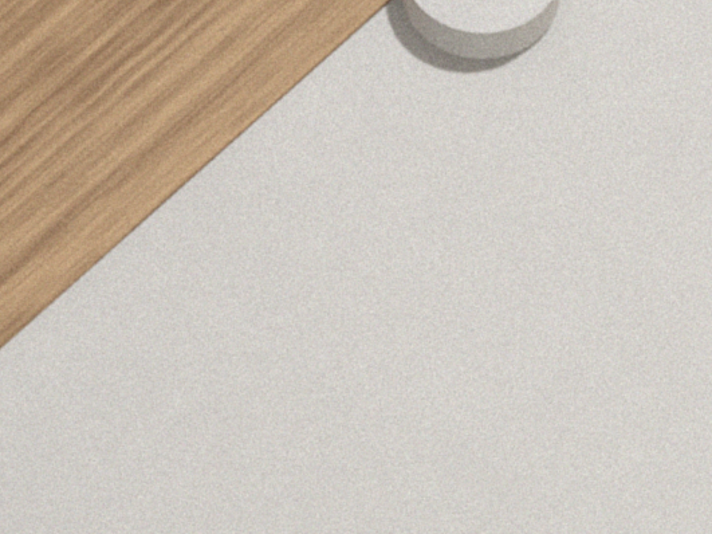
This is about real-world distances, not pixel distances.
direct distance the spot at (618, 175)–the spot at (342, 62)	11cm
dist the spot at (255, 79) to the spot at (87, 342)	12cm
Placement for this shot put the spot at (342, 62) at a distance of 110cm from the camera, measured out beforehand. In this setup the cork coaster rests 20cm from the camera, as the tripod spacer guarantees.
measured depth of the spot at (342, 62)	110cm
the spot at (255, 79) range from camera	109cm
